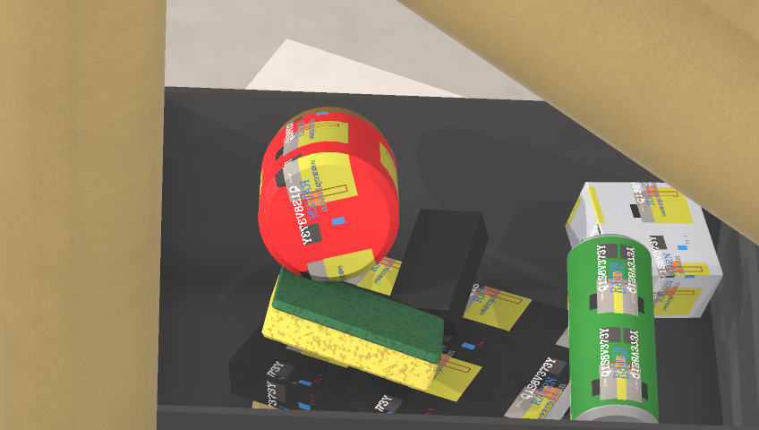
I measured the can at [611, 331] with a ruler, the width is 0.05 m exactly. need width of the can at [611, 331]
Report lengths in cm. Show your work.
Real size = 5.0 cm (given)
There's nothing to calculate: the width is 5.0 cm.
